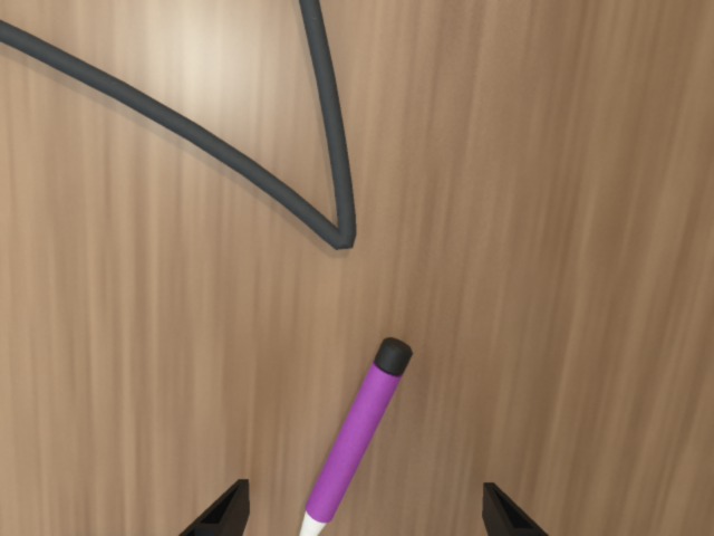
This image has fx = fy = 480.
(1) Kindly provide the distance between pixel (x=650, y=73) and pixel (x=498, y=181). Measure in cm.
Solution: 5.3 cm
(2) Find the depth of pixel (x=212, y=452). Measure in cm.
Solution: 16.5 cm
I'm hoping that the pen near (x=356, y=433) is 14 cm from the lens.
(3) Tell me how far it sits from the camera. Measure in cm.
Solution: 15.2 cm
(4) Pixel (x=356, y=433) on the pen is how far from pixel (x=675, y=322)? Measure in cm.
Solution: 10.9 cm
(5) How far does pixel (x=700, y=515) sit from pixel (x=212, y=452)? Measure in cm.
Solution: 17.4 cm
